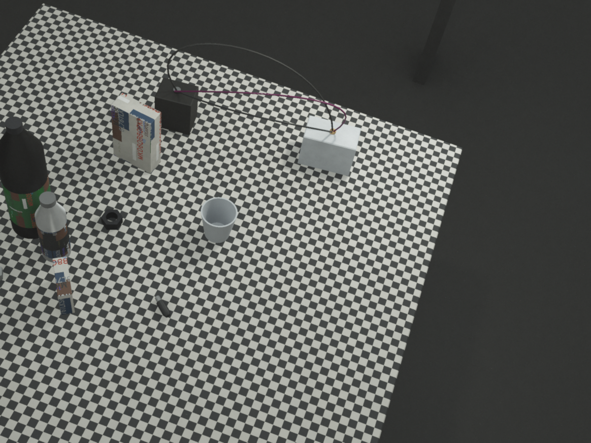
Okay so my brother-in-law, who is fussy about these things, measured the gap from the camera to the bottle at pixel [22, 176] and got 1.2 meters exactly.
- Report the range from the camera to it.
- 1.2 meters
